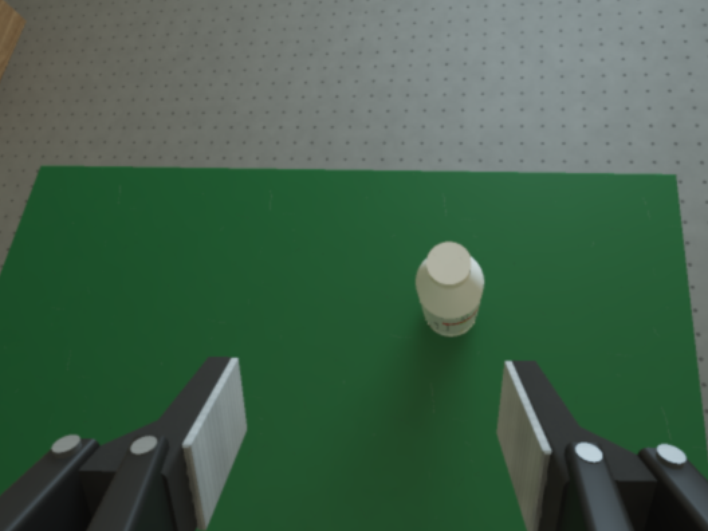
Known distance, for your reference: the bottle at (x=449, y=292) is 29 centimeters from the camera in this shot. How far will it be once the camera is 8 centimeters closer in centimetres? 21 centimeters.
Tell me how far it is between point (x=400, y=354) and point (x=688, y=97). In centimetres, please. 121.2 centimeters.
